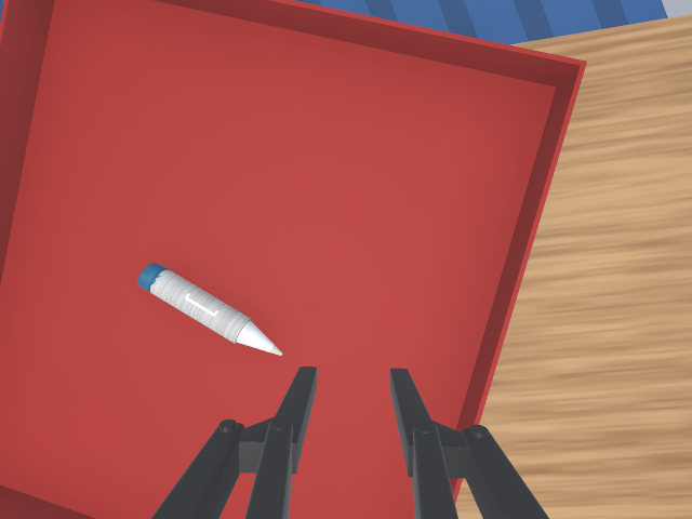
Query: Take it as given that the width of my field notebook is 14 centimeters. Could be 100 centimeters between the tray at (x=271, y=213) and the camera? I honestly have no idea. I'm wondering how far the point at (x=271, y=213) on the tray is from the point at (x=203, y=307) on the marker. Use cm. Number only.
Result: 6.3
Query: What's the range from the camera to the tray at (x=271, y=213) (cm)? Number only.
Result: 21.4
